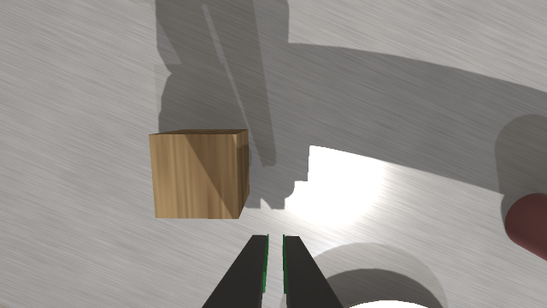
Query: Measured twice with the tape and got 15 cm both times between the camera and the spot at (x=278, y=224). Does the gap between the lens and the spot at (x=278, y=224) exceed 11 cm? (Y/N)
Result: Y
